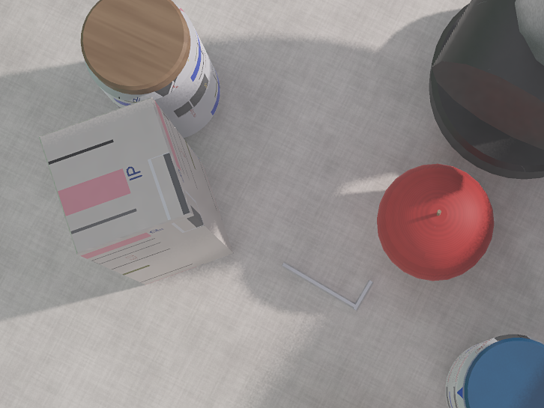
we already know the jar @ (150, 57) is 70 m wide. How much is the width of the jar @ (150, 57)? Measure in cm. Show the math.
70 m can't be right, so I'll go by the picture.
Distance ≈ 70.1 cm
Edges: (112, 99), (192, 25)
Size in pixels = sqrt((192 - 112)^2 + (99 - 25)^2) = 109 px
Focal length ≈ 1090 px
True size = distance * size in pixels / focal length = 70.1 * 109 / 1090 = 7.0 cm
